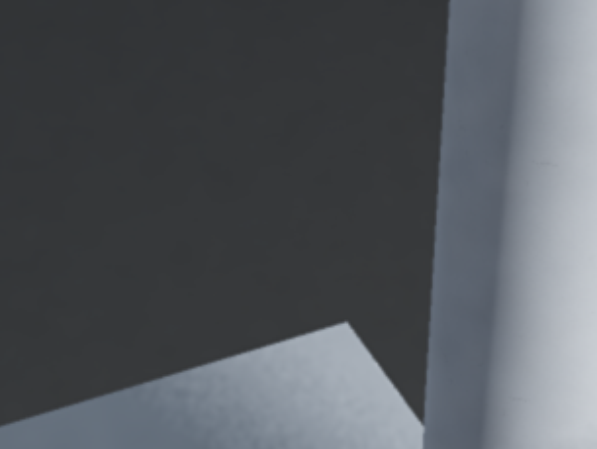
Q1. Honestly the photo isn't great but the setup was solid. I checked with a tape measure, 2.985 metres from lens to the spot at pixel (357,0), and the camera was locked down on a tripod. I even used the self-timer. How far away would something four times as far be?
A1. That would be 11.94 metres.

